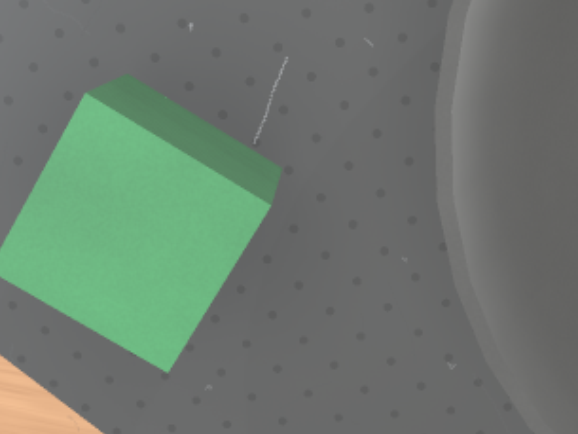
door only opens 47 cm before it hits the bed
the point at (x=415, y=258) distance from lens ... 25 cm
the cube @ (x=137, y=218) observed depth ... 21 cm
